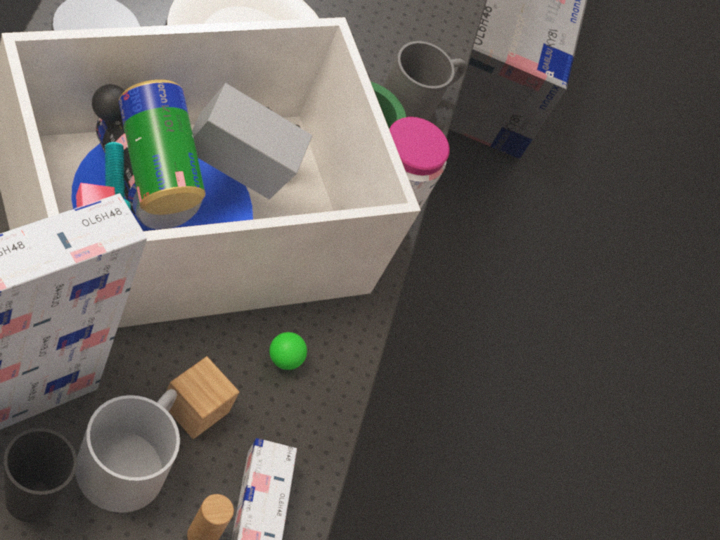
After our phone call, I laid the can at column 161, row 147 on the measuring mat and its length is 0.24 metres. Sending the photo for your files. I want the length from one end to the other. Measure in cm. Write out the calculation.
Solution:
True size = 24.0 cm (as stated)
Answer: 24.0 cm
